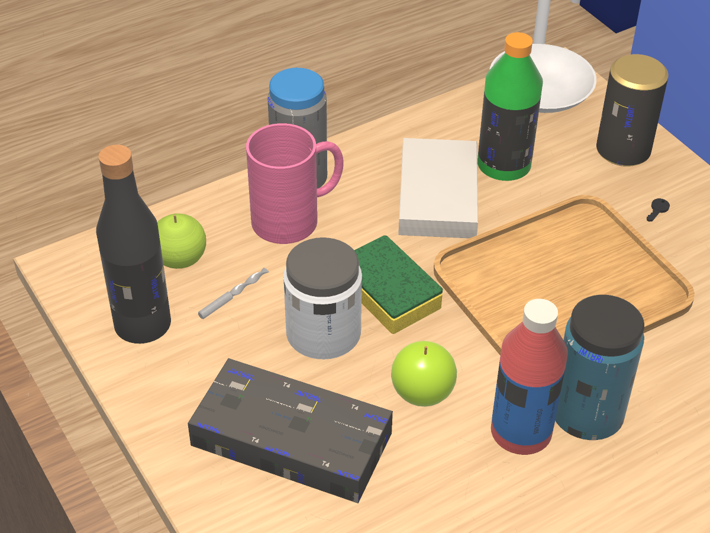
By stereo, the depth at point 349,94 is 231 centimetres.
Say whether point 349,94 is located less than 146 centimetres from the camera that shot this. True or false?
False
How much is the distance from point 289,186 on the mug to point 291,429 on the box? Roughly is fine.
22 centimetres
